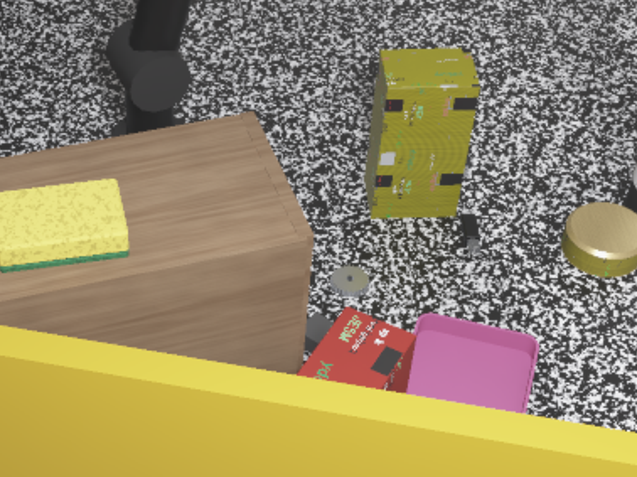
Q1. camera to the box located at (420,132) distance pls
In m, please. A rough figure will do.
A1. About 1.4 m from the camera.

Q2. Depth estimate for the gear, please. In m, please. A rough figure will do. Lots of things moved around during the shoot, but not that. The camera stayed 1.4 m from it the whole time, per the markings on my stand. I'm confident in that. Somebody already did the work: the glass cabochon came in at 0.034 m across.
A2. It's 1.4 m, as stated.

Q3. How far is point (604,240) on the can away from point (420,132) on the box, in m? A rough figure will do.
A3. 0.2 m

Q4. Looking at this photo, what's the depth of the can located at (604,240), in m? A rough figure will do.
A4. Depth: 1.4 m.

